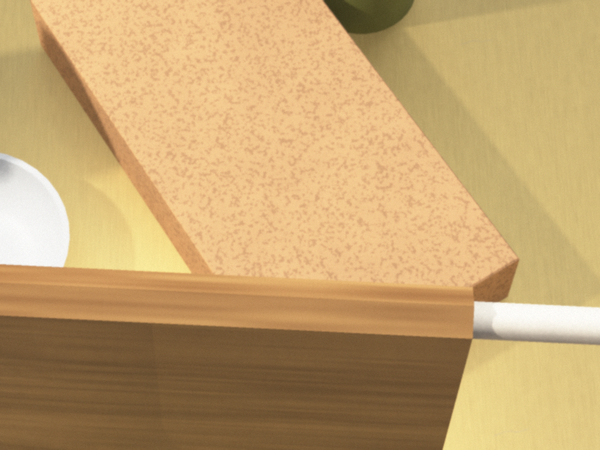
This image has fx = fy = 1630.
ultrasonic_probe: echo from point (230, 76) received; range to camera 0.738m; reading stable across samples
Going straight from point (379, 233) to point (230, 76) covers 0.103m.
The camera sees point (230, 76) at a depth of 0.738m.
